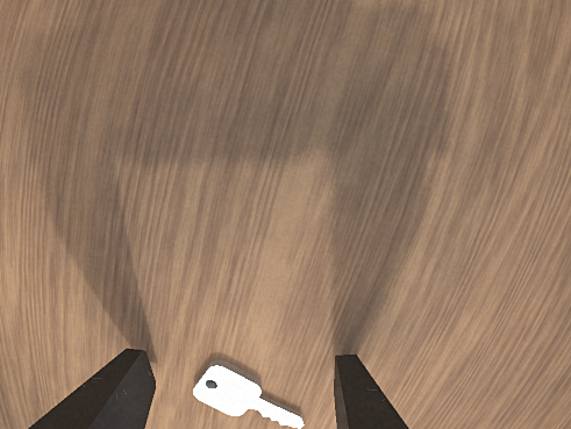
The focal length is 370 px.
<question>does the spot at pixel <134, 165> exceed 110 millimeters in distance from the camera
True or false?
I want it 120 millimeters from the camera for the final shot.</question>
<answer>false</answer>
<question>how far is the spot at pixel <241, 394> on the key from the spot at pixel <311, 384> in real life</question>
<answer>22 millimeters</answer>
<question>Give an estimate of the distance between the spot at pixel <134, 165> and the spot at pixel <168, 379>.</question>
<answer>70 millimeters</answer>
